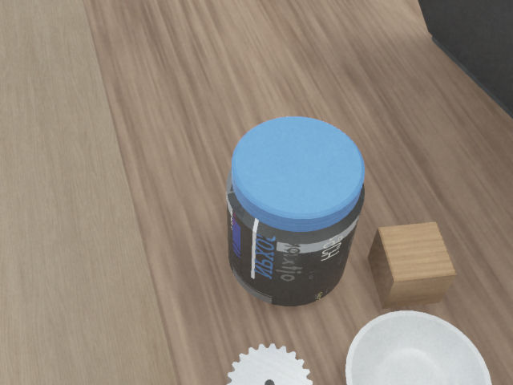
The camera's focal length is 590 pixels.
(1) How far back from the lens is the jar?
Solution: 28.3 cm
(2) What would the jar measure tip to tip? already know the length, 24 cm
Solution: 24 cm
